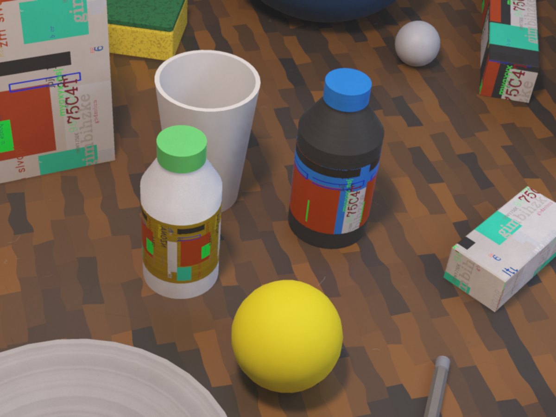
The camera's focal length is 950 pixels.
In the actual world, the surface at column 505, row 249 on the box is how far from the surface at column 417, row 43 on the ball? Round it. ~25 centimeters
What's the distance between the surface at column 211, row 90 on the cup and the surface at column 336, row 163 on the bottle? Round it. ~12 centimeters
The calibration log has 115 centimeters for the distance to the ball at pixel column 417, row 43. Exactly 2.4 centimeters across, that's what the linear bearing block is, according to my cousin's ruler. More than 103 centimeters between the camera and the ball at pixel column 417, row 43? yes
